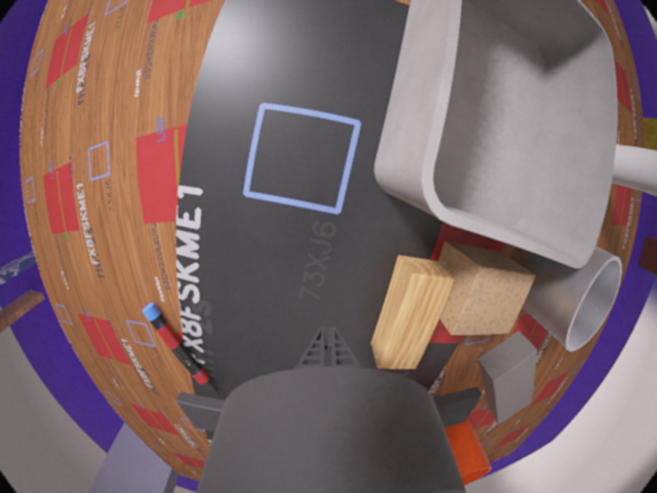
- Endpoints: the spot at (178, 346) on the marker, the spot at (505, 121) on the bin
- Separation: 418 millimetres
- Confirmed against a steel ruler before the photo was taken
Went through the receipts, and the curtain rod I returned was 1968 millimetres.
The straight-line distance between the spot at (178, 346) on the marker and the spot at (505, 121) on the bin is 418 millimetres.
